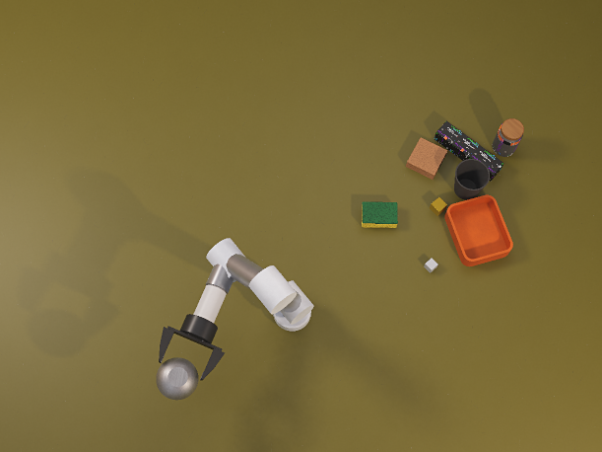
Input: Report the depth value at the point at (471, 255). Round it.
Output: 2.2 m, roughly.
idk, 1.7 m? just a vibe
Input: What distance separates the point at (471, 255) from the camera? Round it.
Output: The depth is 2.2 m.
